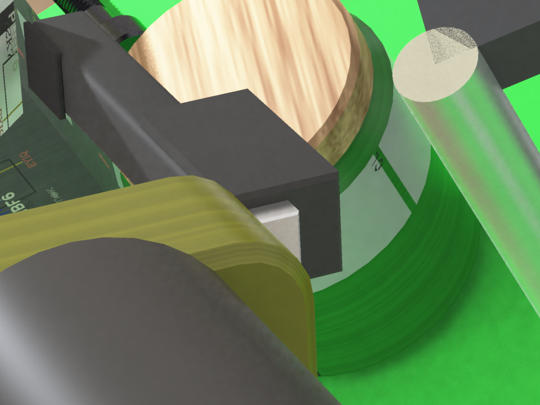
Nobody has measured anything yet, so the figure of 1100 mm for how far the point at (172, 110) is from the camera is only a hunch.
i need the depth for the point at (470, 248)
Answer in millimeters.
around 973 mm
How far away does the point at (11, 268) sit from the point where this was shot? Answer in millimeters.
around 520 mm
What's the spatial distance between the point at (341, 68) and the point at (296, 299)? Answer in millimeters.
around 366 mm
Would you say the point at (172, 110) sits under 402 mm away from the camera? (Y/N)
N
